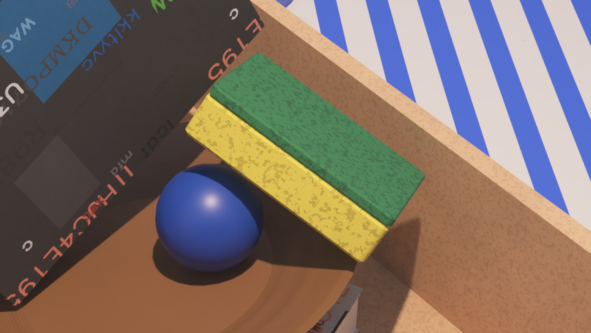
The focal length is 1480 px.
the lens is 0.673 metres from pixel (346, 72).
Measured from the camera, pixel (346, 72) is 0.673 metres away.
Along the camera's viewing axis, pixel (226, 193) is 0.618 metres out.
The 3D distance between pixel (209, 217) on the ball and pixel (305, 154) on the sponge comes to 0.052 metres.
